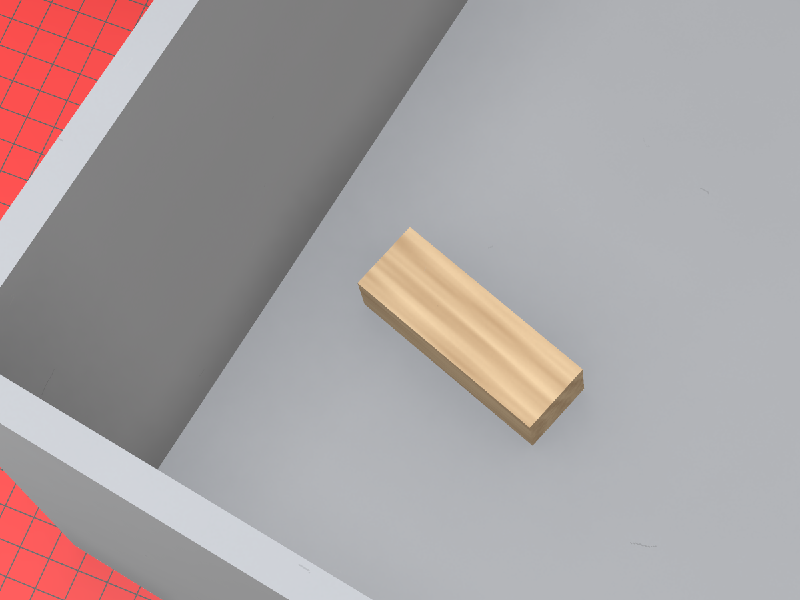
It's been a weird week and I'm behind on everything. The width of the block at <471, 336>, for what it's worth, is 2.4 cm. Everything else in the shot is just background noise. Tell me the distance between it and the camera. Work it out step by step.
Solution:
Actual size ≈ 2.4 cm (your figure)
Edge pixels: (442, 369), (499, 301)
Size in pixels = √((499 − 442)² + (369 − 301)²) = 89 px
Focal length ≈ 2510 px
Depth = focal length × actual size ÷ size in pixels = 2510 × 2.4 ÷ 89 = 67.7 cm
